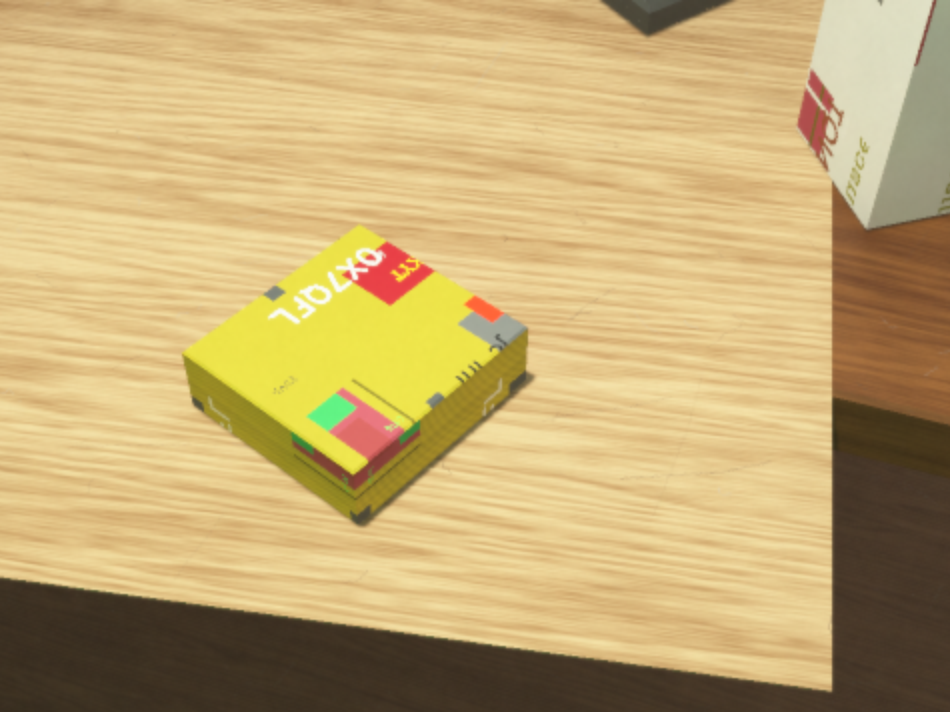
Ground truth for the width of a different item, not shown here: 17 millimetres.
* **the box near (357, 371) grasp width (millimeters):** 84
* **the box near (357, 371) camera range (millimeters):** 444
